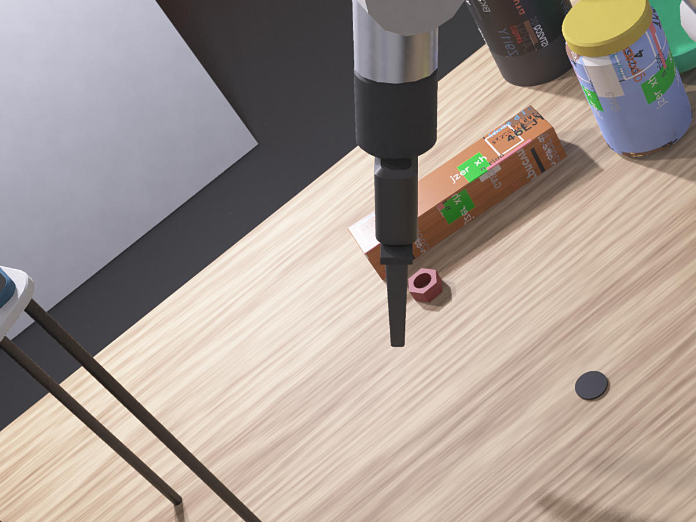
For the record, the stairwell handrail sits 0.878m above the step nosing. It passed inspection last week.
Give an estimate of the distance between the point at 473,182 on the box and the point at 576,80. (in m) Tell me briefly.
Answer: Straight line: 0.167m.
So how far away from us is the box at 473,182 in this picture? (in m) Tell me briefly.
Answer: That's 1.022m.
